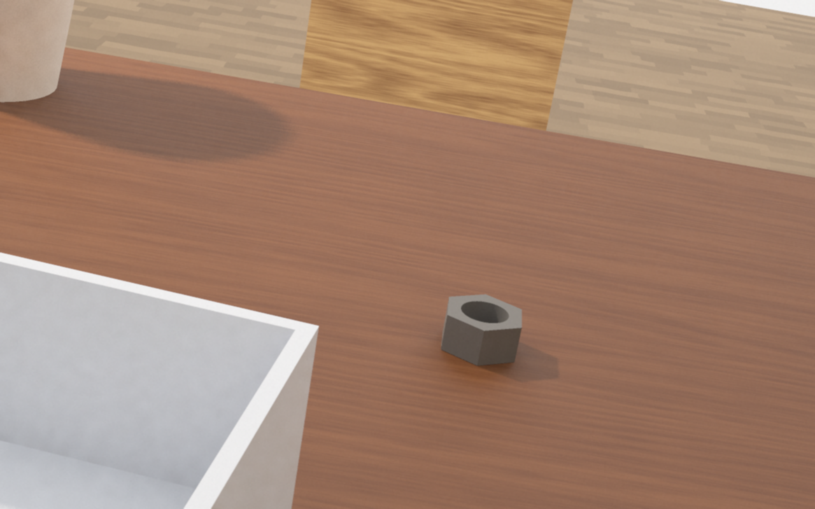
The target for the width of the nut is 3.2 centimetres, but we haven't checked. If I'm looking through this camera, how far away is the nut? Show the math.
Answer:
Real size ≈ 2.6 cm
Endpoints: (444, 323), (519, 337)
Size in the image = √((519 - 444)² + (337 - 323)²) = 76 px
Focal length ≈ 1470 px
Depth = focal length × real size / size in the image = 1470 × 2.6 / 76 = 50.3 cm
